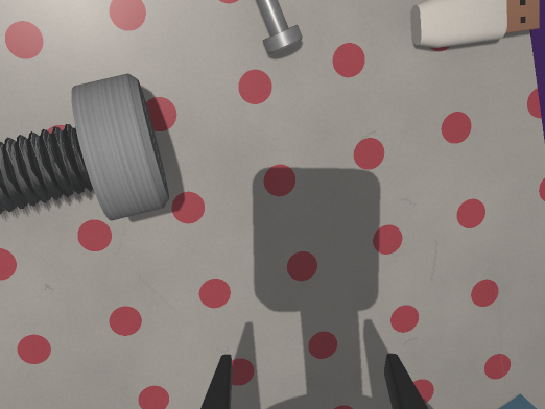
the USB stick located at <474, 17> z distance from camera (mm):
181
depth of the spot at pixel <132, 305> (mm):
190
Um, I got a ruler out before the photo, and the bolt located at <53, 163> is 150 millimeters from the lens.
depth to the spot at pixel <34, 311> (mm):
184
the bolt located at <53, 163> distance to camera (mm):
150
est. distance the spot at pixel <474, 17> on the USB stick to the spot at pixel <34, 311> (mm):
165
